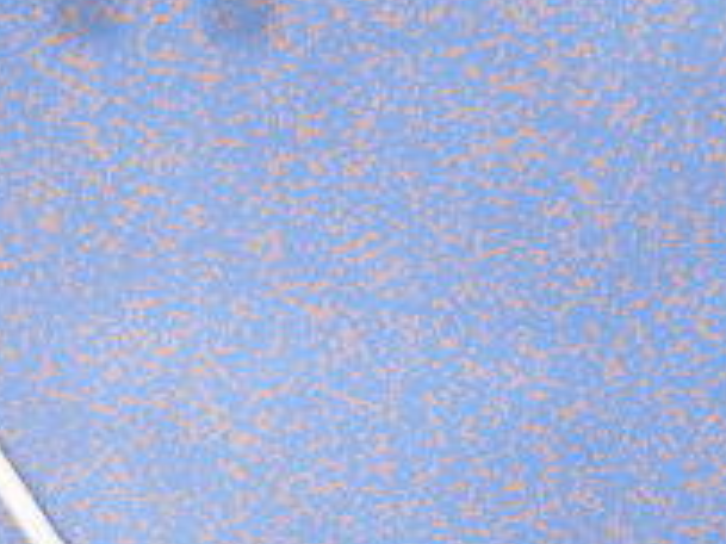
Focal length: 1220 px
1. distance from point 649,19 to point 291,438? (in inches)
It's about 3.2 inches.
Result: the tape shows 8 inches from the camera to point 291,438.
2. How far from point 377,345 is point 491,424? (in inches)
Straight line: 0.9 inches.
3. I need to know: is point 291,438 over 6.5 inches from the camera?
Yes.
